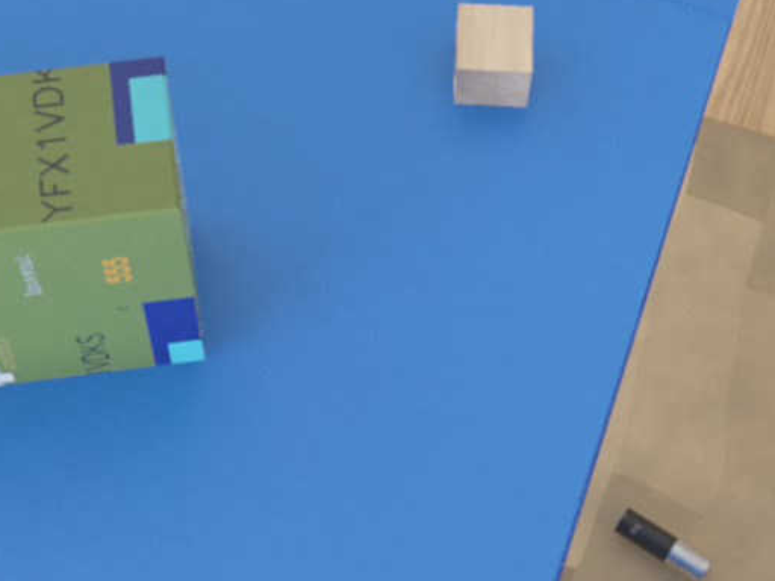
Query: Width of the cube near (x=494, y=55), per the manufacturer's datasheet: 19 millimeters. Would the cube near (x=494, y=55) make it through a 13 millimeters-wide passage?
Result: nope
